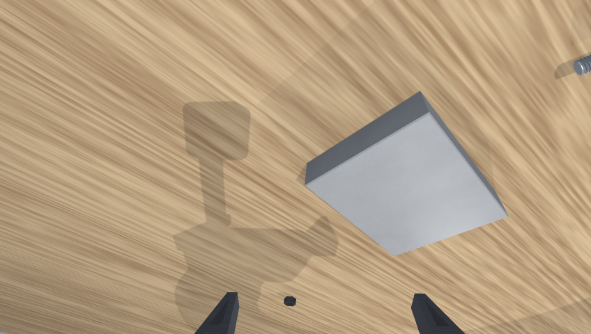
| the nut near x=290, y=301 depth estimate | 0.36 m |
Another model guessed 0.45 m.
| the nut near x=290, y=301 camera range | 0.36 m |
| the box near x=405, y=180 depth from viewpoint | 0.19 m |
